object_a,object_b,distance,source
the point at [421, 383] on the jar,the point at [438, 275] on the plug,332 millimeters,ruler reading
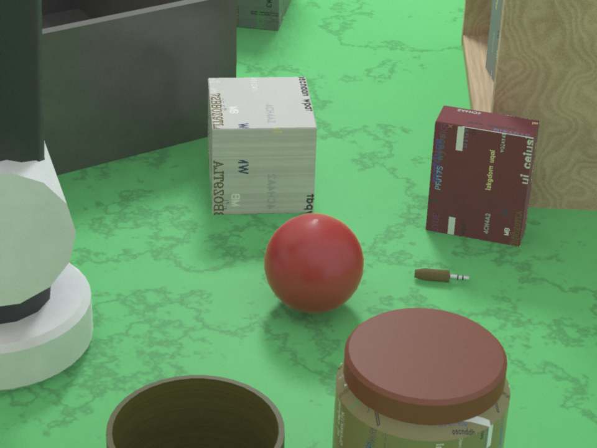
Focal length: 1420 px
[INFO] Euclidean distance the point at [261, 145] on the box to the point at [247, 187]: 36 millimeters
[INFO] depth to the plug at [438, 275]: 979 millimeters
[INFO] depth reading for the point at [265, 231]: 1035 millimeters
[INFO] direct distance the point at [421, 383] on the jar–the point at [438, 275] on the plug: 332 millimeters
